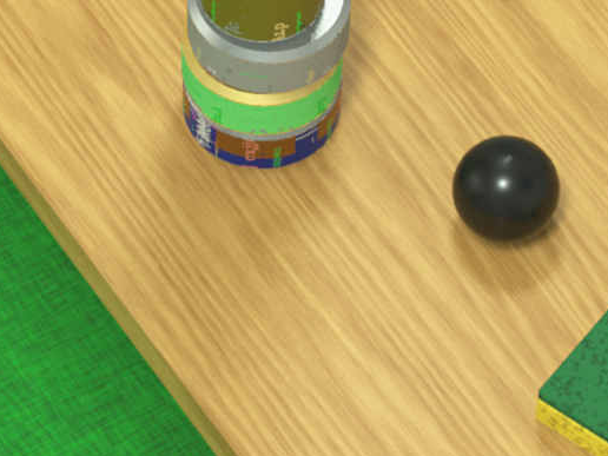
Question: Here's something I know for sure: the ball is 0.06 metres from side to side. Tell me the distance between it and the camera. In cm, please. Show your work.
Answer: True span = 6.0 cm (your figure)
Edge pixels: (453, 189), (559, 189)
Apparent span = 559 - 453 = 106 px
Focal length ≈ 4390 px
Distance = focal length × true span / apparent span = 4390 × 6.0 / 106 = 248.5 cm
